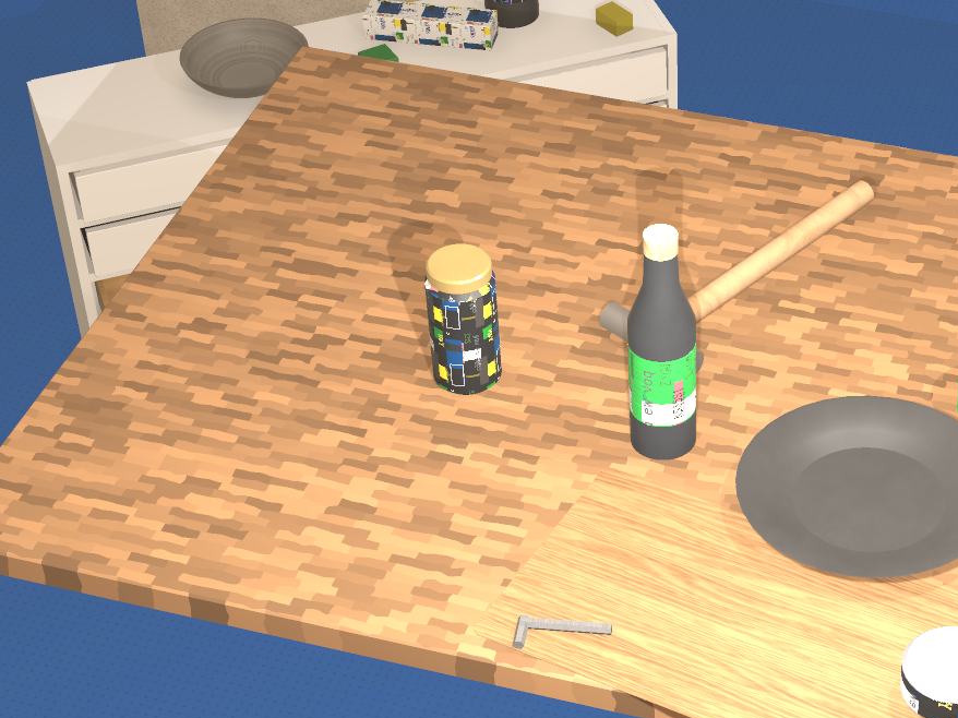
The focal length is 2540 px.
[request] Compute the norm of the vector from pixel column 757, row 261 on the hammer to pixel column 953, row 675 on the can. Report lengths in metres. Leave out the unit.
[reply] 0.58
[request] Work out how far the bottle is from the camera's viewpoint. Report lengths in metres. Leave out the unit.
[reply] 2.2
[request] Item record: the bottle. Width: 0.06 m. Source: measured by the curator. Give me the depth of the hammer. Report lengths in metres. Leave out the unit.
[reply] 2.51
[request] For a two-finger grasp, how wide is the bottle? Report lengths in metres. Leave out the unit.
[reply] 0.06
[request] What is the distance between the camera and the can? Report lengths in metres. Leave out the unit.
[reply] 2.08
